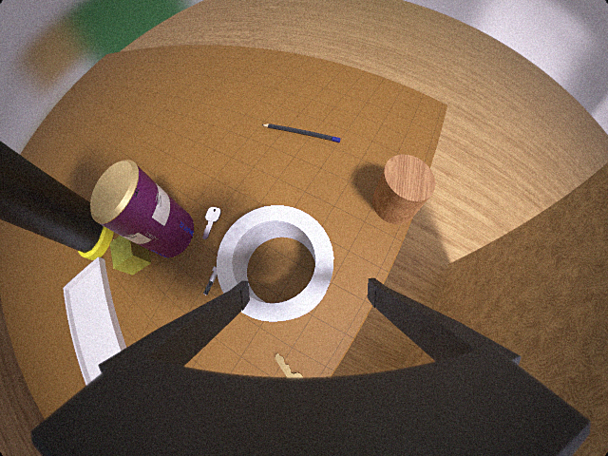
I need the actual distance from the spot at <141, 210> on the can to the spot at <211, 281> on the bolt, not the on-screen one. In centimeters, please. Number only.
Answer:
11
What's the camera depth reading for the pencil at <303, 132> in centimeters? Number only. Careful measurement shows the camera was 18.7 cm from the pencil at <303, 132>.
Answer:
18.7
